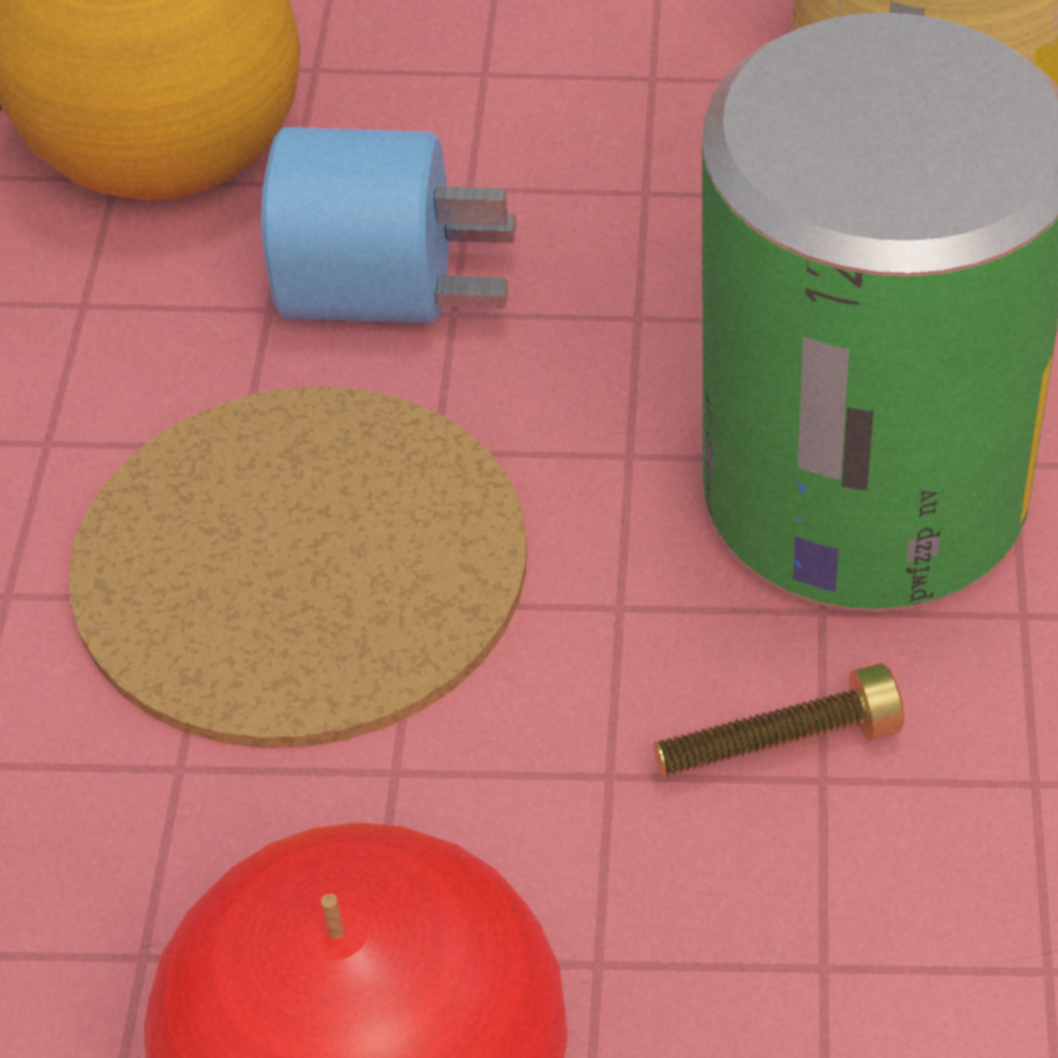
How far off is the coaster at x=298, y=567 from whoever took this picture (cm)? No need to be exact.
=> 53
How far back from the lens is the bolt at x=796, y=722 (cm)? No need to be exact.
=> 50
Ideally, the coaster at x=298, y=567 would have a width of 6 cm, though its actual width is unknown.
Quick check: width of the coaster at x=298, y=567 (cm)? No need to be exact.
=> 10
